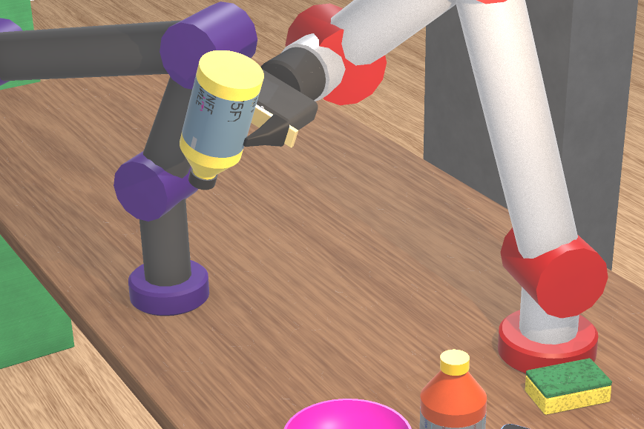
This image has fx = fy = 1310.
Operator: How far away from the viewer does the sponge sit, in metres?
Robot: Approximately 1.53 metres
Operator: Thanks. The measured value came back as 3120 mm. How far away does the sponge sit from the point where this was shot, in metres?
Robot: 3.12 metres
